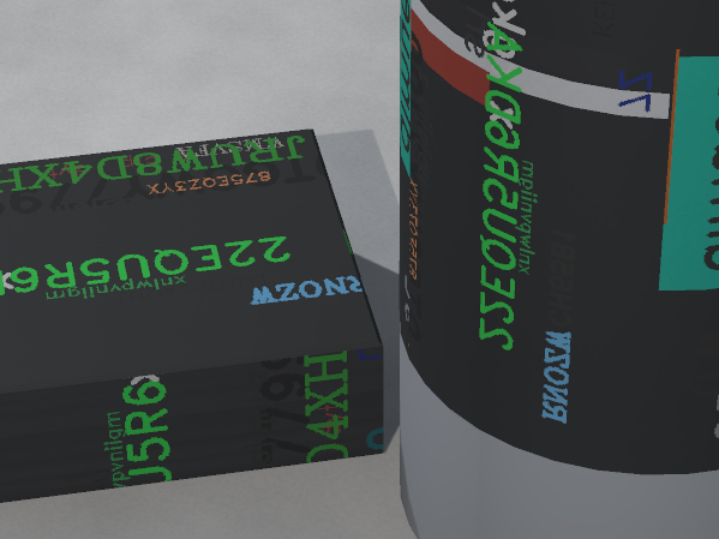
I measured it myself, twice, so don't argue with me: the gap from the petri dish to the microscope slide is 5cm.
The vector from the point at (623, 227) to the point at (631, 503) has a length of 6cm.
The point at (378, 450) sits 53cm from the camera.
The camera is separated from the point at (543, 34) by 42cm.
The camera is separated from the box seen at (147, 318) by 53cm.
